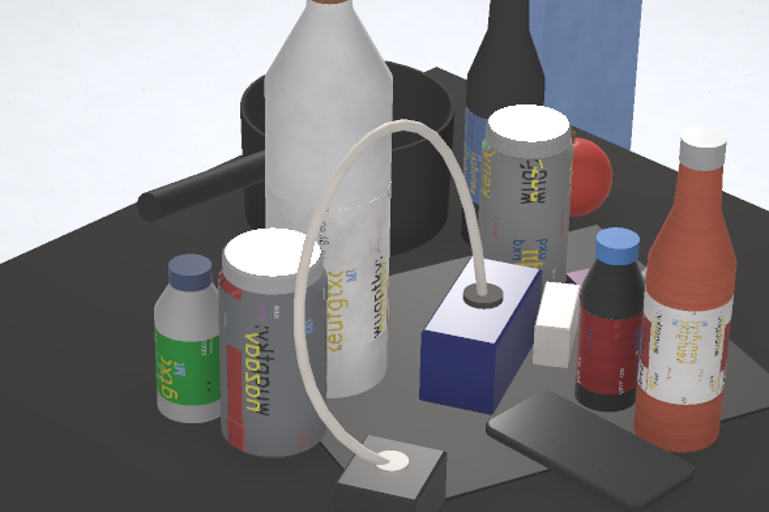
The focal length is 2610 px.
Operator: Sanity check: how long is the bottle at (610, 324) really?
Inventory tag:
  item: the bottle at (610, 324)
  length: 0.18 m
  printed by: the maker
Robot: 0.18 m
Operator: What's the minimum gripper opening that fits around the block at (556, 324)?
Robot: 0.04 m
